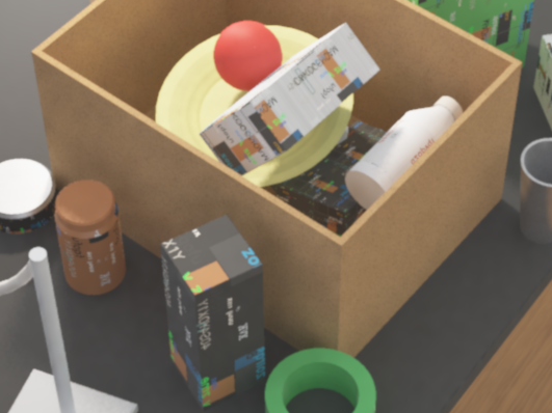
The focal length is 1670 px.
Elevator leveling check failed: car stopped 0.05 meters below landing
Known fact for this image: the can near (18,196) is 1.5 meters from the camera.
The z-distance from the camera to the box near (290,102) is 1.34 meters.
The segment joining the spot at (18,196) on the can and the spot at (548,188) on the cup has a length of 0.47 meters.
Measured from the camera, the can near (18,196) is 1.5 meters away.
